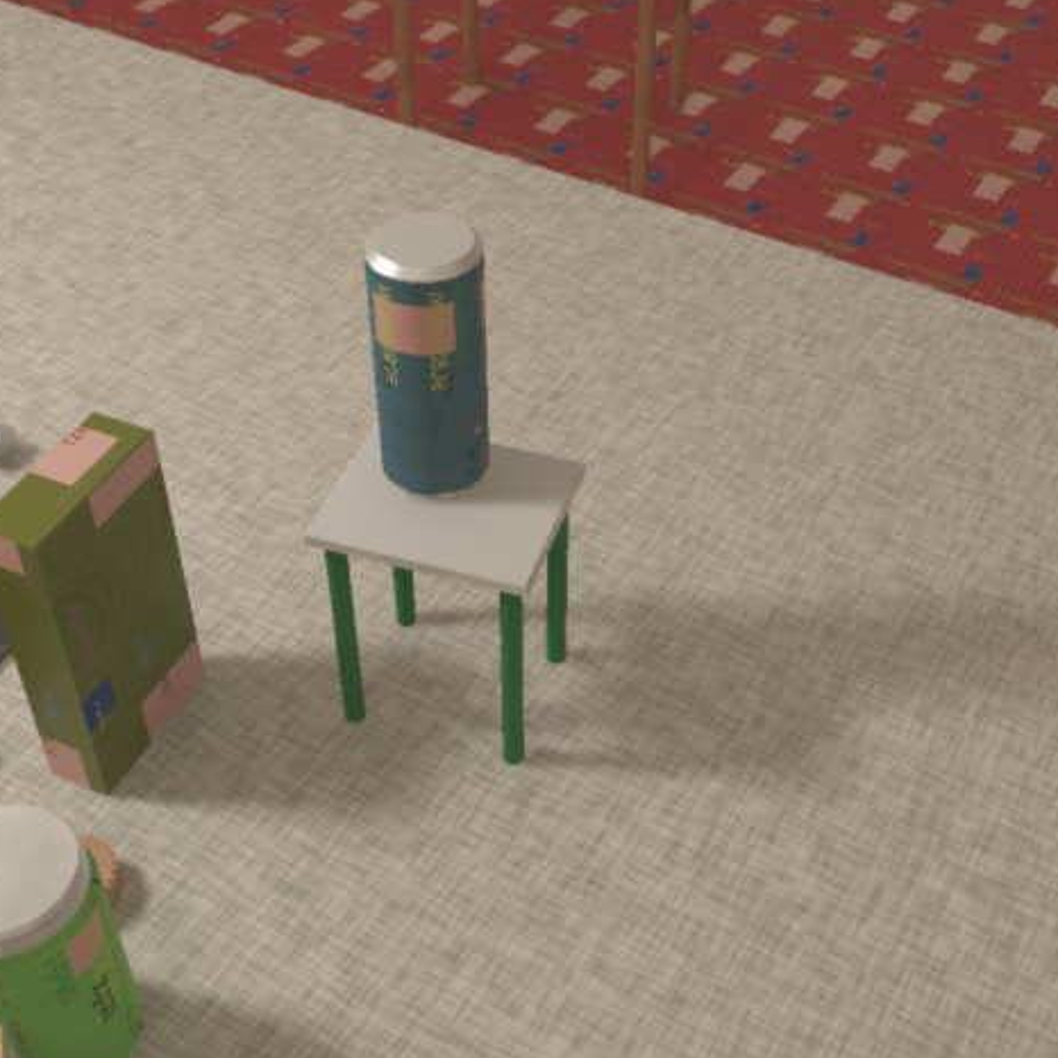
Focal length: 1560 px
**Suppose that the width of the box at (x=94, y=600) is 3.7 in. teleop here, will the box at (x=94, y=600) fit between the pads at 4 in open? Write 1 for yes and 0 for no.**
1

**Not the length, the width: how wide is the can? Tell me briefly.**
The true width of the can is 2 in.

